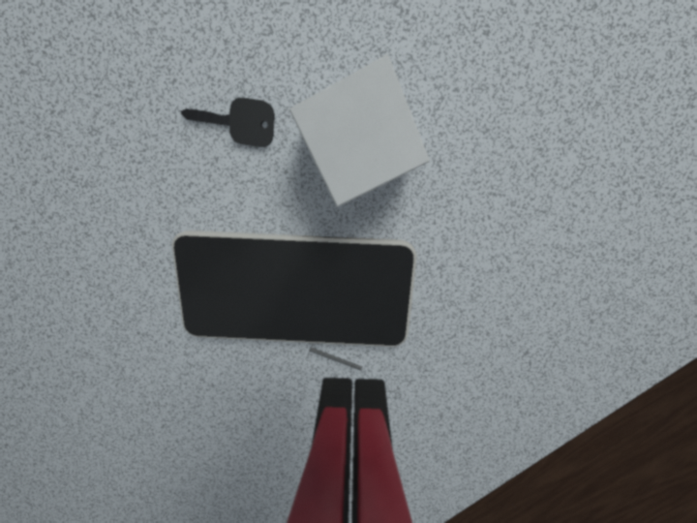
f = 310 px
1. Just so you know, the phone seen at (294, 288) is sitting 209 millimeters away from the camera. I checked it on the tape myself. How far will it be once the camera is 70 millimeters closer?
That comes to 139 millimeters.
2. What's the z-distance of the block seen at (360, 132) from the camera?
It's 141 millimeters away.
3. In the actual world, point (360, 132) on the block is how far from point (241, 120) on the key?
It comes to 84 millimeters.
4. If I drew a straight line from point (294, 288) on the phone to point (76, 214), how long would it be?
Straight line: 153 millimeters.
